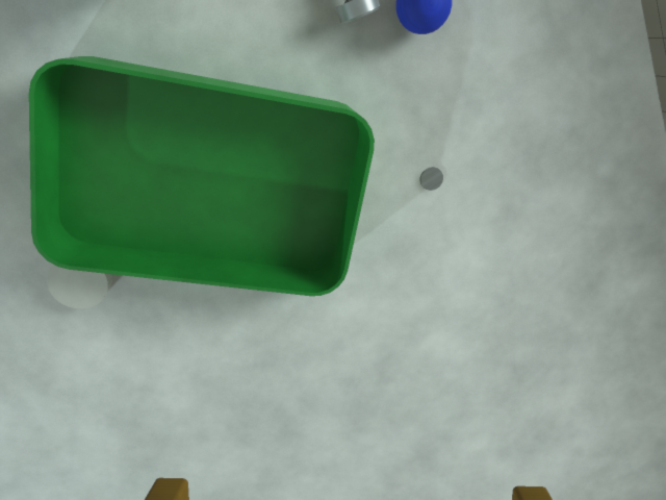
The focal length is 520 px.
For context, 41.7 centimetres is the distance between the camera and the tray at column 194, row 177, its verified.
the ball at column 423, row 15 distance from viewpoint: 36.1 centimetres
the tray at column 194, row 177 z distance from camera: 41.7 centimetres
